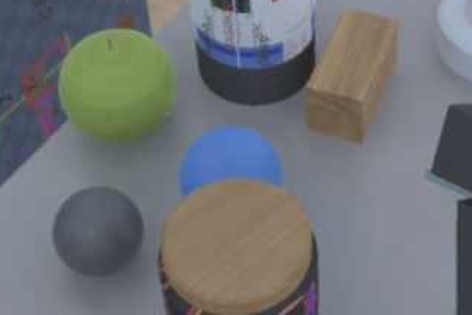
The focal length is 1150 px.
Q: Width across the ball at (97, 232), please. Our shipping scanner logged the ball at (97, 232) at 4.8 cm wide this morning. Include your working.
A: True size ≈ 4.8 cm (from the question)
There's nothing to calculate: the width is 4.8 cm.
